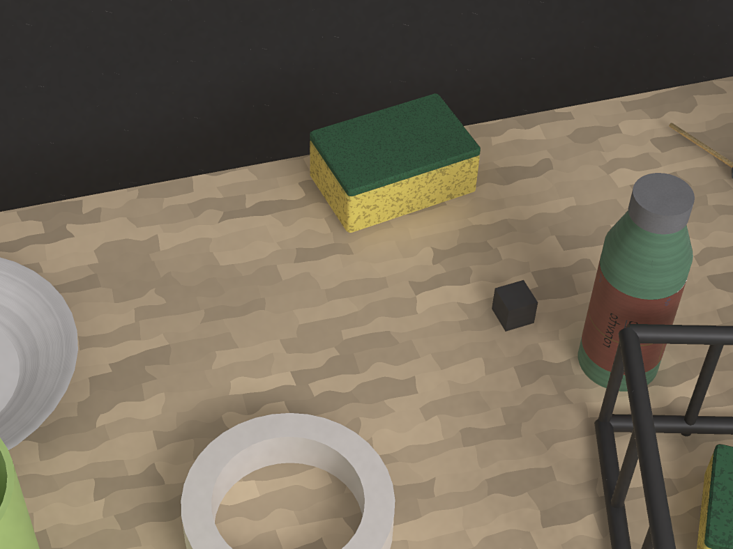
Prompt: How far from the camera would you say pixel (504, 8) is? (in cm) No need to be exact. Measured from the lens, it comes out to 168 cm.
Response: 168 cm

